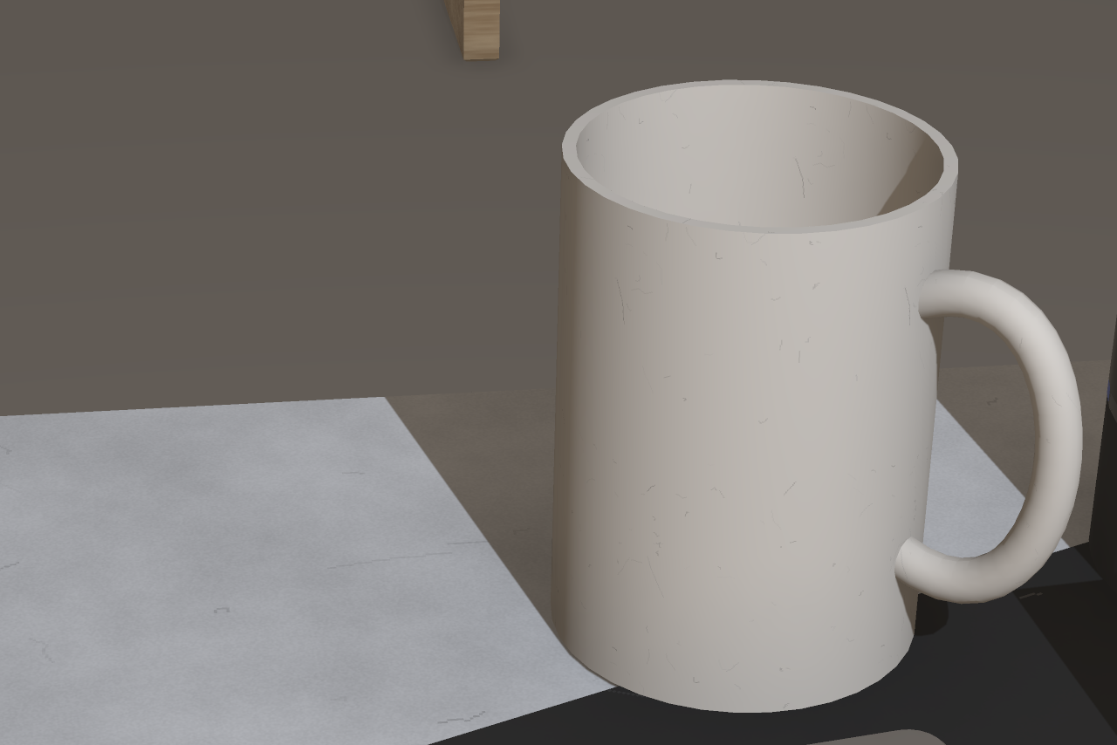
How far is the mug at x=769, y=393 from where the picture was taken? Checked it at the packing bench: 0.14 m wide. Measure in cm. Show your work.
Physical span = 14.0 cm (as stated)
Endpoints: (556, 391), (1080, 404)
Span in pixels = √((1080 - 556)² + (404 - 391)²) = 524 px
Focal length ≈ 2780 px
Depth = focal length × physical span / span in pixels = 2780 × 14.0 / 524 = 74.3 cm
